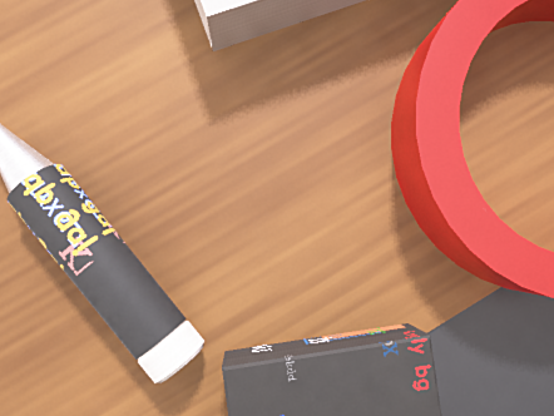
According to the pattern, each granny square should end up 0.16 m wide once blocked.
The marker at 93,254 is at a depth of 0.139 m.
